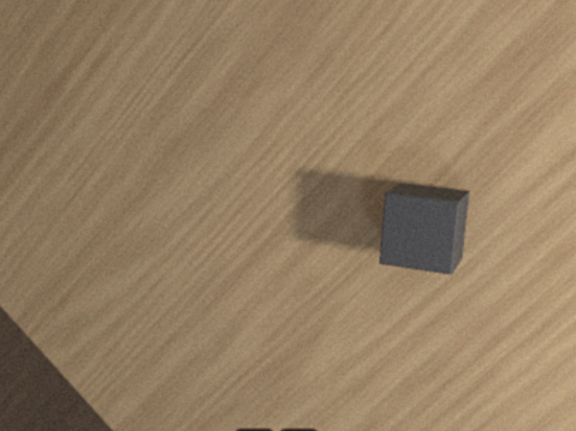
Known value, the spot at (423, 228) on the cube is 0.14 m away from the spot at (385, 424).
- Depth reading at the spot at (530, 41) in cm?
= 39.6
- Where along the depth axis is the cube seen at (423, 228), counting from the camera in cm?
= 39.4
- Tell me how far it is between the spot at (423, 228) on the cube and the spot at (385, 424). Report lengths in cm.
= 14
